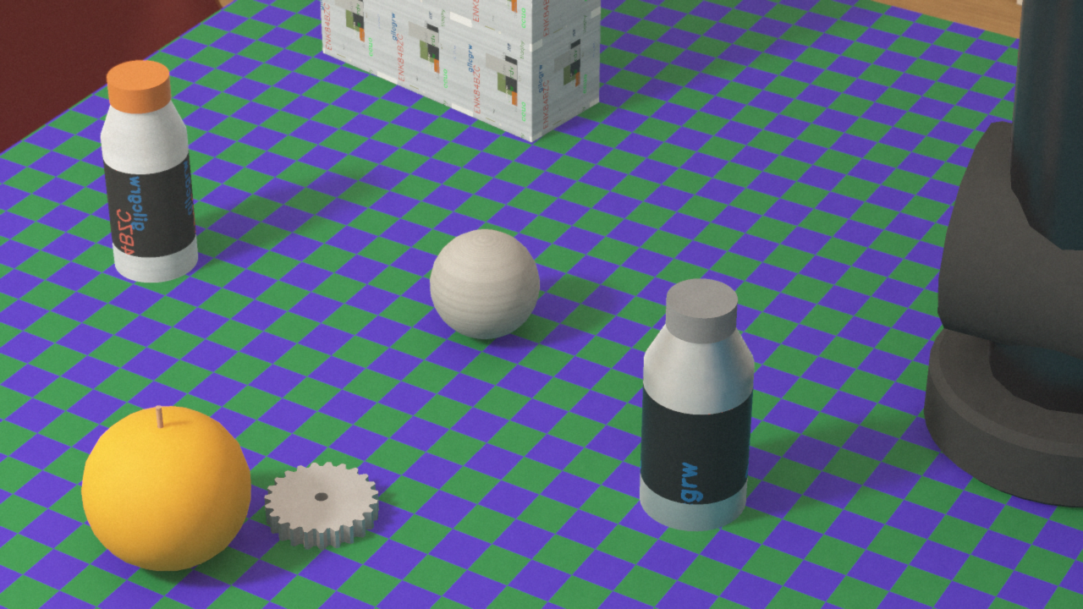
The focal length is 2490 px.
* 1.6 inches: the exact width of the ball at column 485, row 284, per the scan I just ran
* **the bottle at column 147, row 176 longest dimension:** 3.5 inches.
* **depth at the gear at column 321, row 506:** 33.4 inches.
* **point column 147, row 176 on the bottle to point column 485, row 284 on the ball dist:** 5.5 inches.
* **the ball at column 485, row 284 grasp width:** 1.6 inches.
